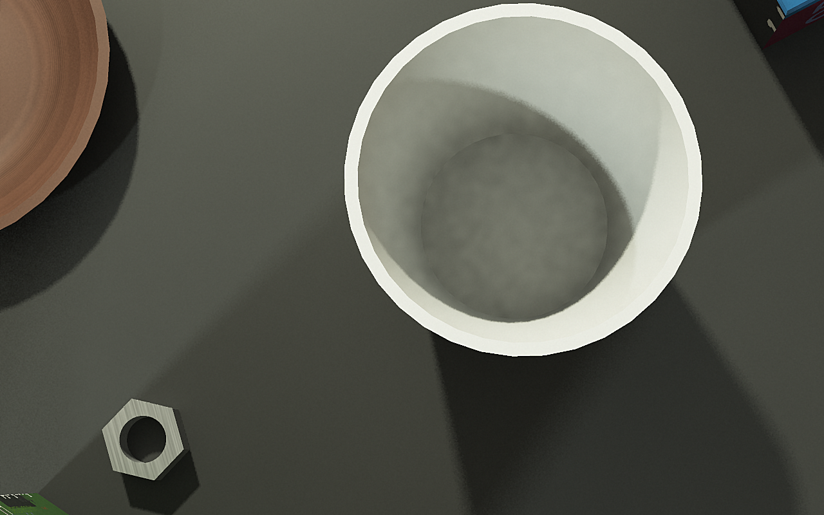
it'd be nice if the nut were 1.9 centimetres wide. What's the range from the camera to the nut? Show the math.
Physical span ≈ 2.4 cm
Opposite edges: (102, 429), (189, 450)
Span in the image = √((189 − 102)² + (450 − 429)²) = 89 px
Focal length ≈ 1760 px
Distance = focal length × physical span ÷ span in the image = 1760 × 2.4 ÷ 89 = 47.5 cm
